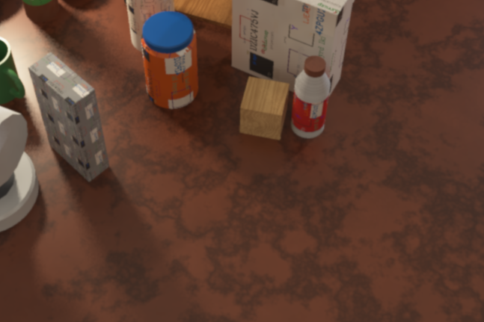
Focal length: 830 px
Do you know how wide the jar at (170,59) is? around 77mm
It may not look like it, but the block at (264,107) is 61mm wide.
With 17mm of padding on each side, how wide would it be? 95mm
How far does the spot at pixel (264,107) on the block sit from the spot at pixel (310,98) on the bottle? around 70mm
